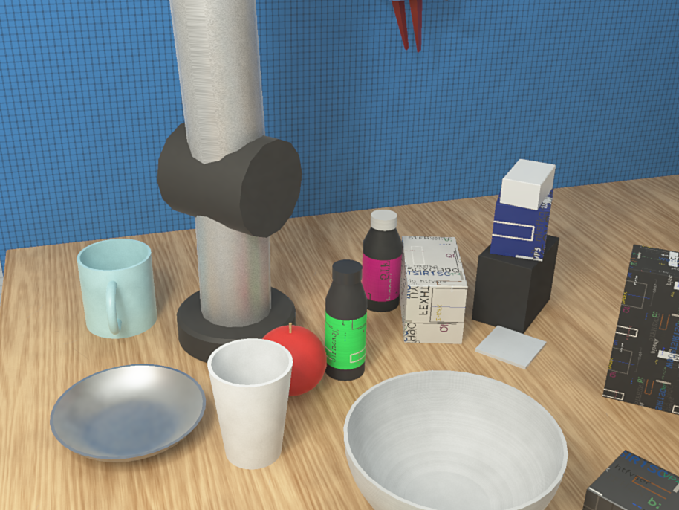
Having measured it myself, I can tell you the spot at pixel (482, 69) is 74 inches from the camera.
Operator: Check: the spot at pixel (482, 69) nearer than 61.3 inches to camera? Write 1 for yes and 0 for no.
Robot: 0
